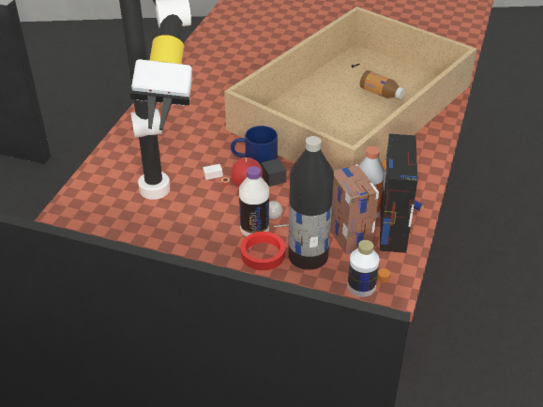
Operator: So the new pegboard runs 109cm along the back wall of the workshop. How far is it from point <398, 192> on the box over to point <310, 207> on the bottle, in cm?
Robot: 19cm
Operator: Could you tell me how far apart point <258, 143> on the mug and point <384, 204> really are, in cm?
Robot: 45cm
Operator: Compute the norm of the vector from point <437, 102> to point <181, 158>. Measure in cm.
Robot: 70cm
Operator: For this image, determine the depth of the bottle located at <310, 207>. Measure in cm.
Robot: 156cm
